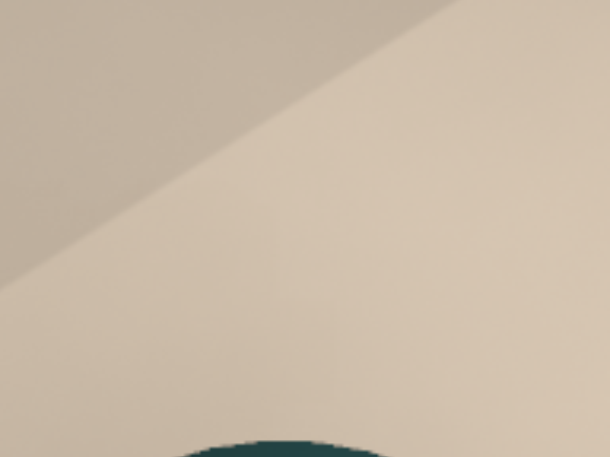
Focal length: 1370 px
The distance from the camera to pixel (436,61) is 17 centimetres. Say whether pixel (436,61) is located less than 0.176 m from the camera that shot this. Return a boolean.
true

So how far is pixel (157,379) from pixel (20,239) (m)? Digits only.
0.026

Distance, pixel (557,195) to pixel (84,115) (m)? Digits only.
0.06

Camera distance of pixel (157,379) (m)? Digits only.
0.179

